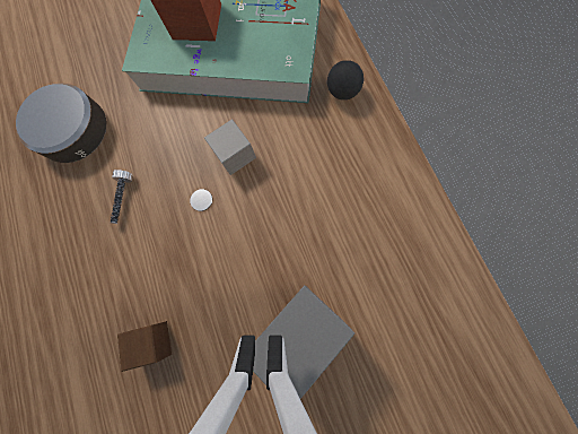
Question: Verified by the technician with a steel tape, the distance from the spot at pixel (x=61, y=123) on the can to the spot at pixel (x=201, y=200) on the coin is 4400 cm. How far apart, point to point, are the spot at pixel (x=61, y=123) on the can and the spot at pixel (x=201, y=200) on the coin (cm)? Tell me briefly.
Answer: About 17 cm, going by the photo. Is 4400 cm a typo?

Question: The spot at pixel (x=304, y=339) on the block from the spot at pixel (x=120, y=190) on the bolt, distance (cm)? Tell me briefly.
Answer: Just about 25.1 cm.

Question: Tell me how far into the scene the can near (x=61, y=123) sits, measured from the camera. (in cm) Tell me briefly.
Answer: Estimated at 31.5 cm.

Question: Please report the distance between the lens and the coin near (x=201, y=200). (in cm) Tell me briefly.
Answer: Roughly 32.2 cm.

